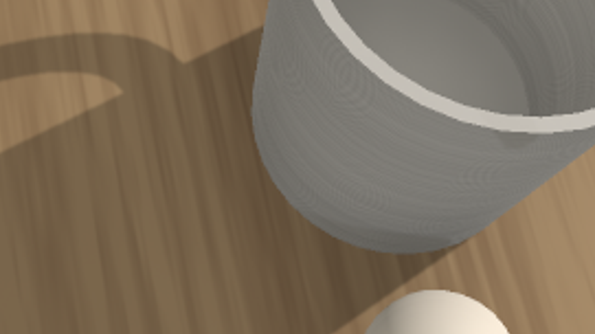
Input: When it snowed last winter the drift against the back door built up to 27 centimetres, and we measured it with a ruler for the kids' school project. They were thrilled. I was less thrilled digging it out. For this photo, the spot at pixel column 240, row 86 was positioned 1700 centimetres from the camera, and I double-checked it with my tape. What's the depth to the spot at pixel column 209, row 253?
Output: 25.5 centimetres
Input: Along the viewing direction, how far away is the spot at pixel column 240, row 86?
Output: Roughly 27 centimetres. The 1700 centimetres figure must have the wrong number or unit.
